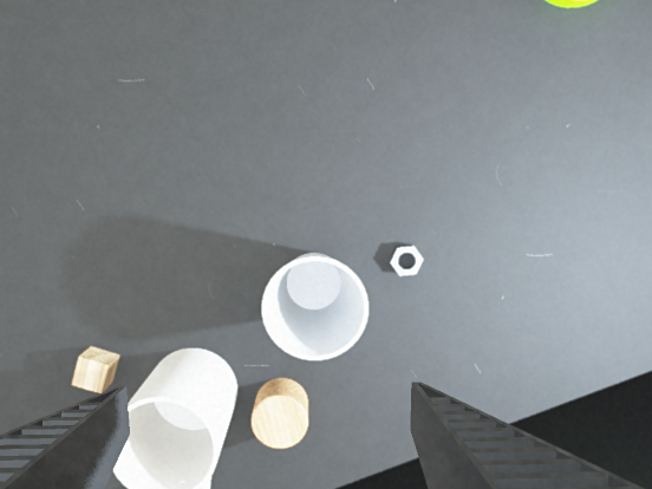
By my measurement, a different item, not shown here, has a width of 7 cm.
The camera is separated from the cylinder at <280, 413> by 44 cm.
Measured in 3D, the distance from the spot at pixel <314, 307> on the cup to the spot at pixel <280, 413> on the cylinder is 10 cm.
